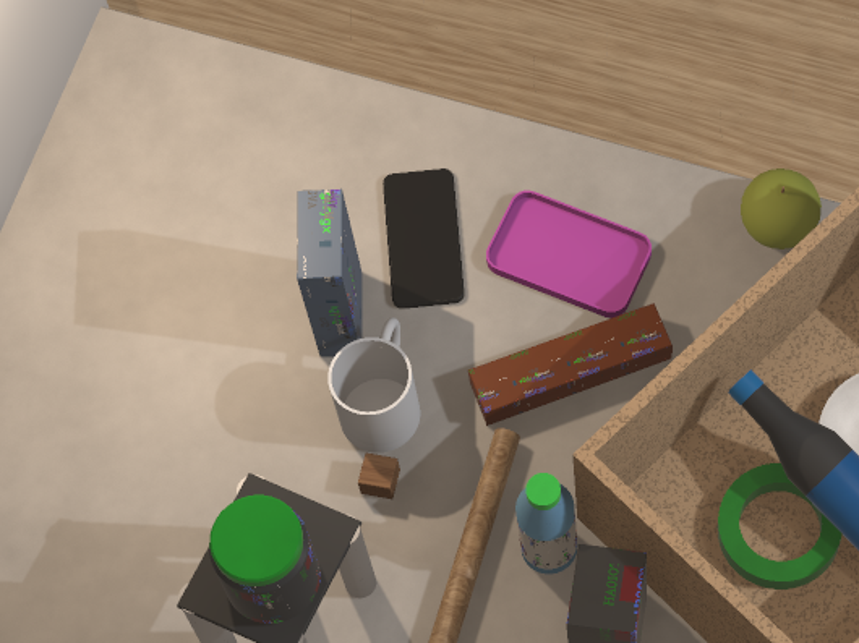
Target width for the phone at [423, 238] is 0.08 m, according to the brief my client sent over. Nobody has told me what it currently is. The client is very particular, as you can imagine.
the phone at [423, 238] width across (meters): 0.07
